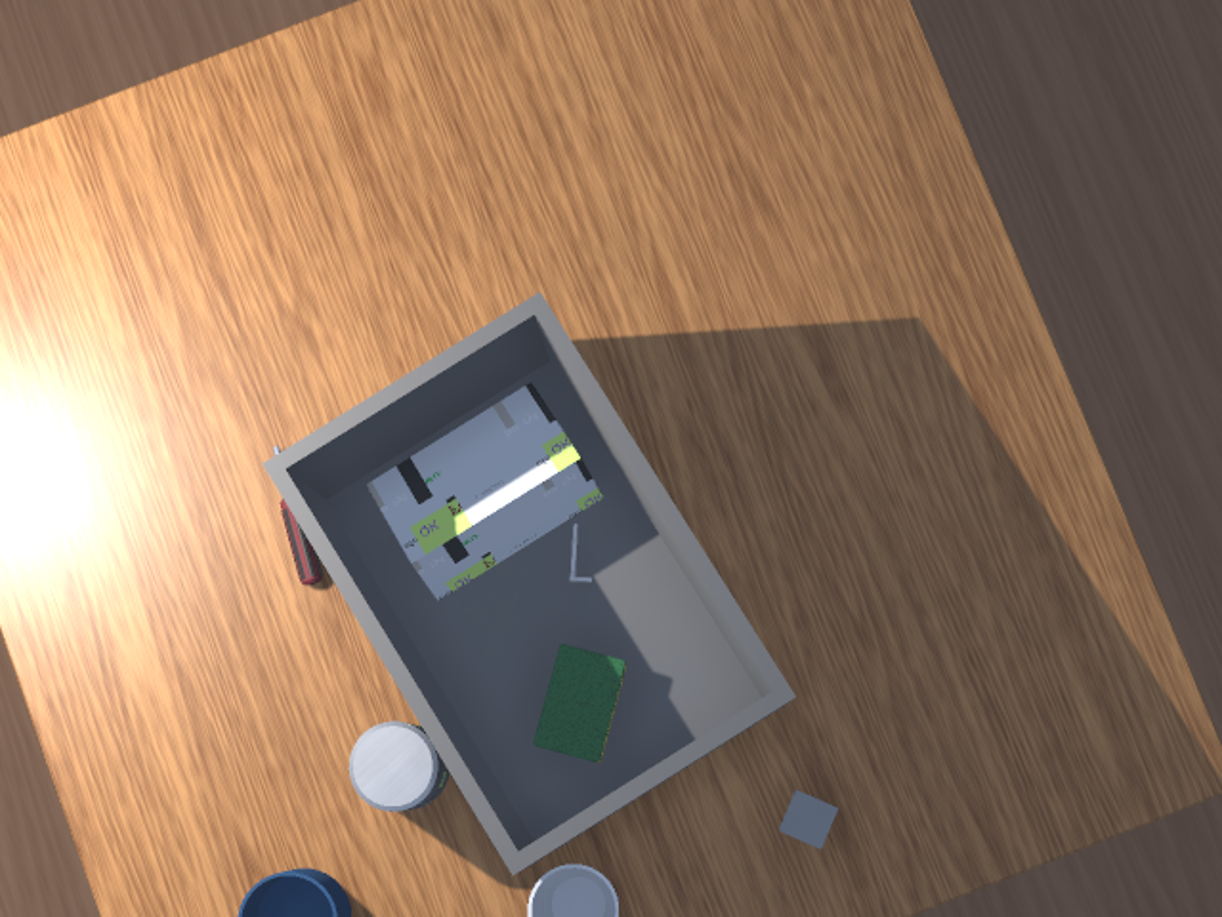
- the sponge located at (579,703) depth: 206 cm
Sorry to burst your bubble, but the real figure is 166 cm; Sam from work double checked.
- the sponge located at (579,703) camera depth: 166 cm
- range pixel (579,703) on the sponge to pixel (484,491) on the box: 16 cm
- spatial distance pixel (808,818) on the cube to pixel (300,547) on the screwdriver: 40 cm
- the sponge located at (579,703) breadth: 5 cm
